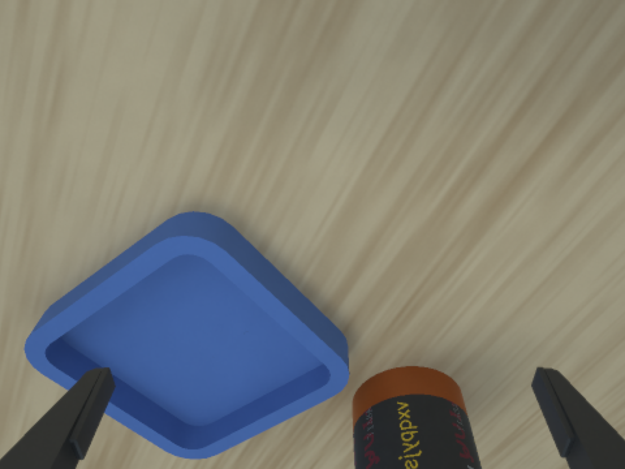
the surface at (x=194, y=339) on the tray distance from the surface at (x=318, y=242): 0.068 metres.
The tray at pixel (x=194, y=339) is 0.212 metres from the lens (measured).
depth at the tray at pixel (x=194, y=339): 0.212 metres.
